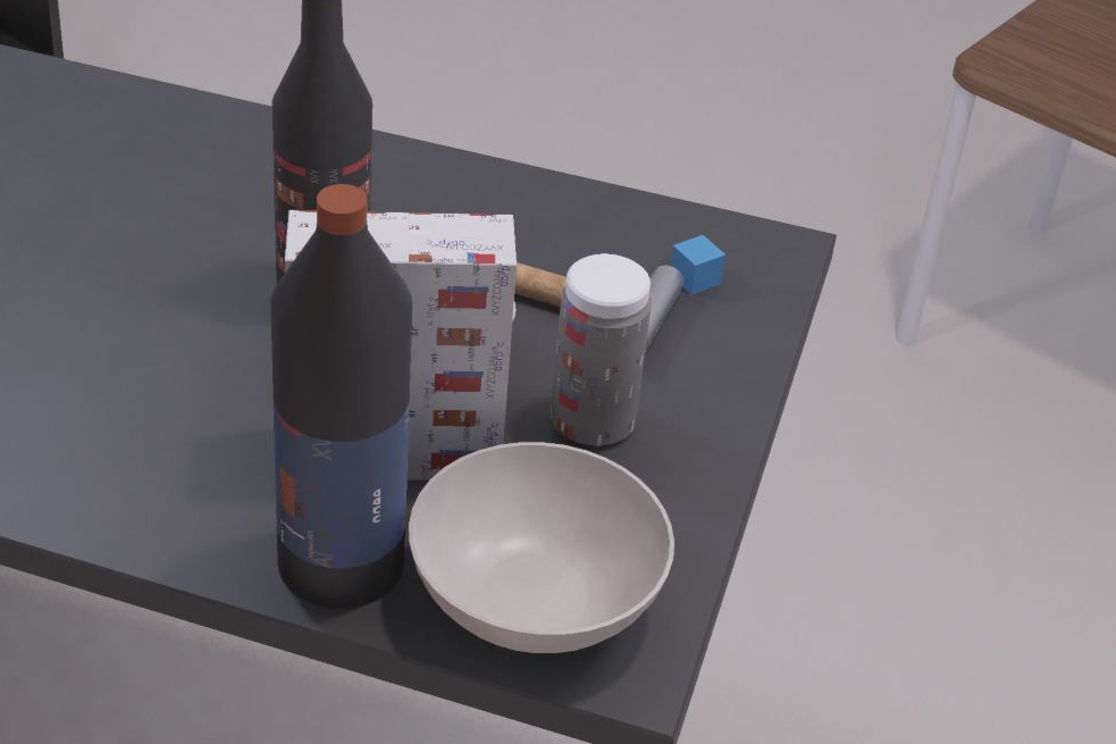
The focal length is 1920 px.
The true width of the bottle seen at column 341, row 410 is 85 millimeters.
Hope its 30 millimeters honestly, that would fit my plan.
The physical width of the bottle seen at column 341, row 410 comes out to 85 millimeters.
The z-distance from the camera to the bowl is 1348 millimeters.
